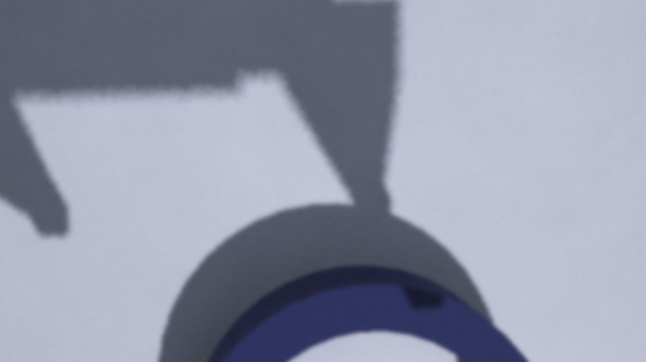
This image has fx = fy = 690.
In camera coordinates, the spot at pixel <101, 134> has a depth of 0.197 m.
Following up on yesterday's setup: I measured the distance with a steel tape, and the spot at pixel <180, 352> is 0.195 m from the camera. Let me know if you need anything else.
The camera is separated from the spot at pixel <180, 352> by 0.195 m.
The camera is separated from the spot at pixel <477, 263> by 0.203 m.
